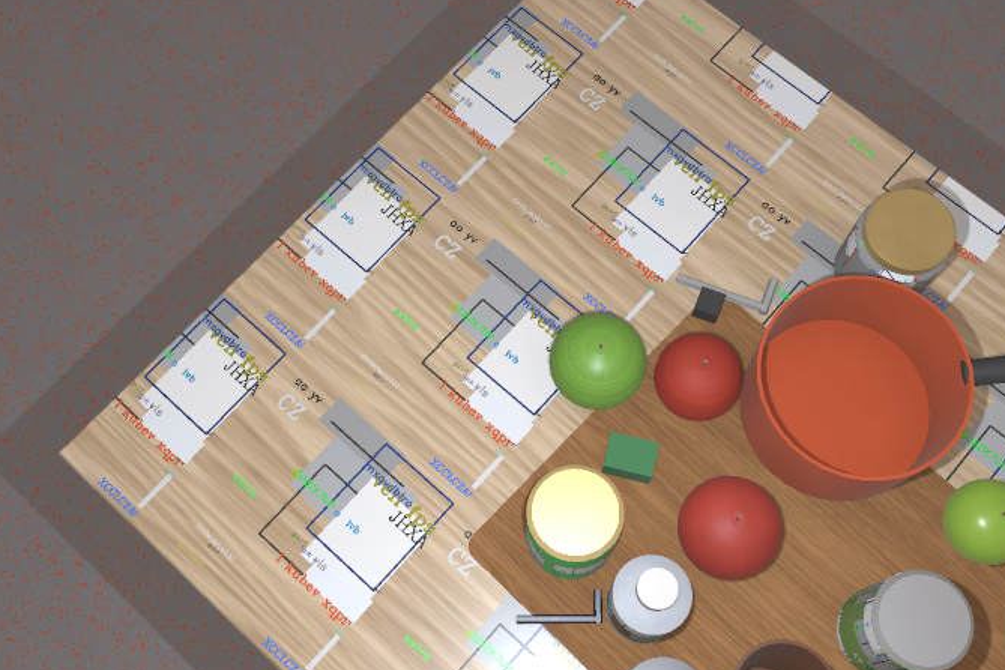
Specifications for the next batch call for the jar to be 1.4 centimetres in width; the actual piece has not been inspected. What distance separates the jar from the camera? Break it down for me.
Real size: about 8.0 cm
Opposite edges: (852, 228), (953, 247)
Size in pixels = sqrt((953 - 852)^2 + (247 - 228)^2) = 103 px
Focal length: about 1180 px
Distance from the camera = focal length * real size / size in pixels = 1180 * 8.0 / 103 = 91.7 cm
